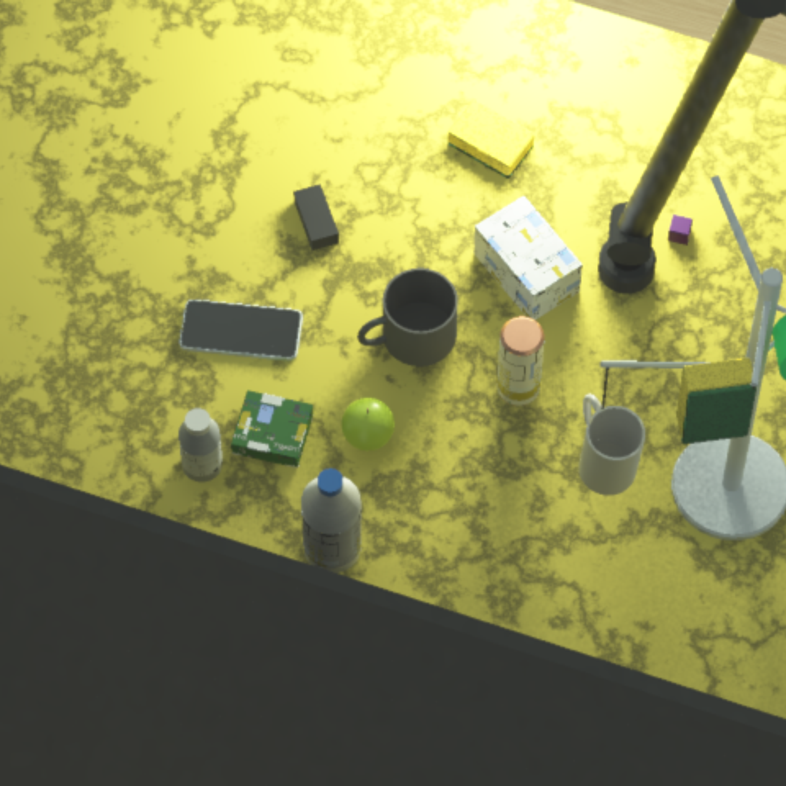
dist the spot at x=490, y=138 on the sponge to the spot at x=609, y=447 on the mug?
0.53m
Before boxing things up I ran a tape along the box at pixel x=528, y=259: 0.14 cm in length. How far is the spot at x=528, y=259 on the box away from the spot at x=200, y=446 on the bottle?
0.48m
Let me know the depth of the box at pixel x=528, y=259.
4.25m
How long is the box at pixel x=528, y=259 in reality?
I think there's been a mix-up: it looks like 0.14m, not 0.14 cm.
